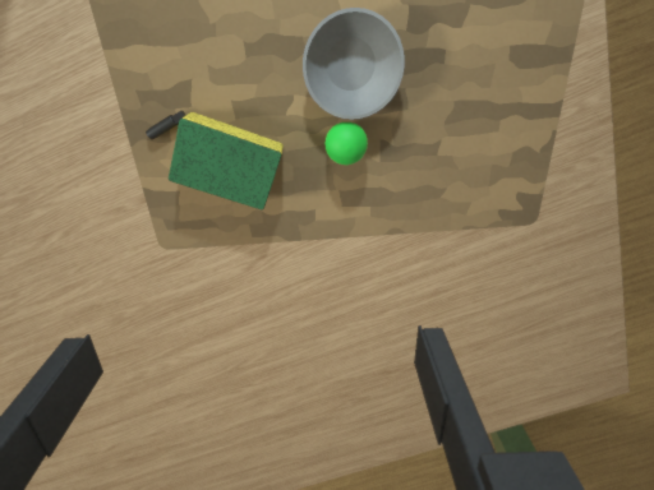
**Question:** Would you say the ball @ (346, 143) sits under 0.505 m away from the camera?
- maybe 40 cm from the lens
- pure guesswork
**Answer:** yes

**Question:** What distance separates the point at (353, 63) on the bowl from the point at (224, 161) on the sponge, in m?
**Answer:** 0.157

